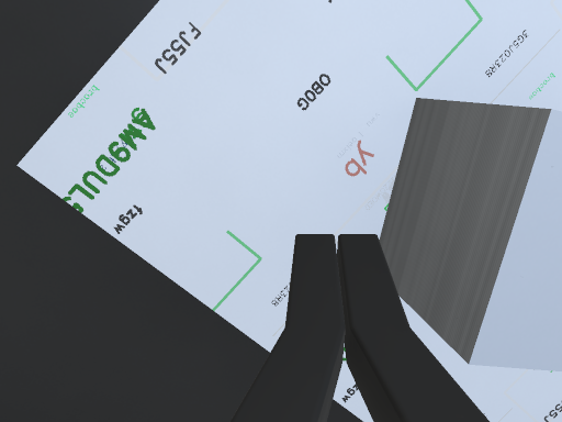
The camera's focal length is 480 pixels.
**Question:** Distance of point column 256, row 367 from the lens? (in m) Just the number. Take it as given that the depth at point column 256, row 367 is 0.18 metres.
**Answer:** 0.18

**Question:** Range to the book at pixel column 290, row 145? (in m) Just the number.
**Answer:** 0.133

